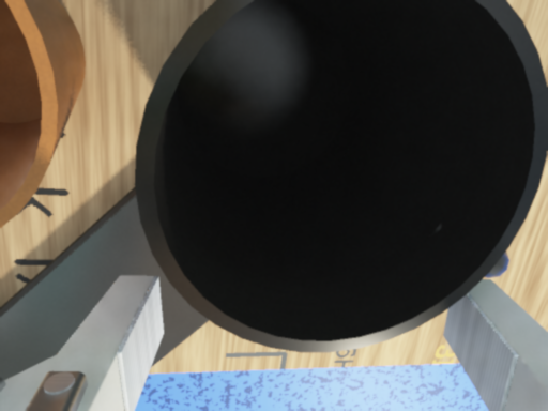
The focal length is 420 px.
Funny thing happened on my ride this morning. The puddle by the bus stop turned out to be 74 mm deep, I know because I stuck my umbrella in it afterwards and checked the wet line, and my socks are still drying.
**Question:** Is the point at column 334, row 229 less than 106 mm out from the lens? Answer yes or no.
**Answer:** No

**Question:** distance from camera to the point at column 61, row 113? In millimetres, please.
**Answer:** The camera is 96 mm from the point at column 61, row 113.

